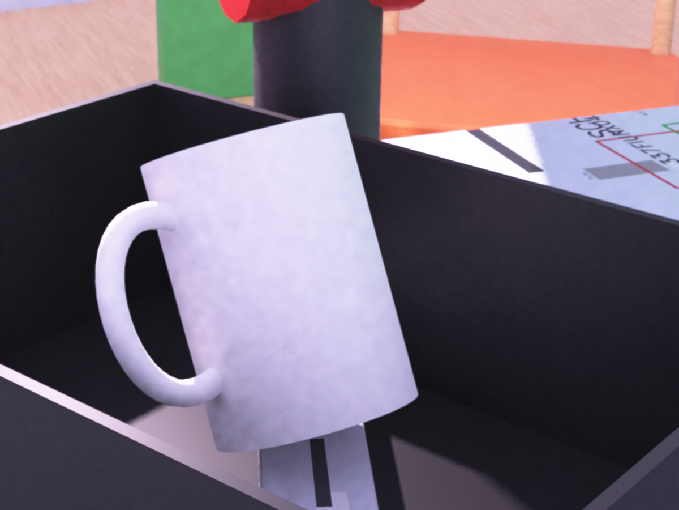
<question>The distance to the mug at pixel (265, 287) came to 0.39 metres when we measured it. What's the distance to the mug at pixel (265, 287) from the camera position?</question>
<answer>0.39 metres.</answer>
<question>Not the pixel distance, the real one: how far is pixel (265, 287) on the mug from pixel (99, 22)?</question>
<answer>2.747 metres.</answer>
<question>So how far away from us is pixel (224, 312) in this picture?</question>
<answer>0.394 metres.</answer>
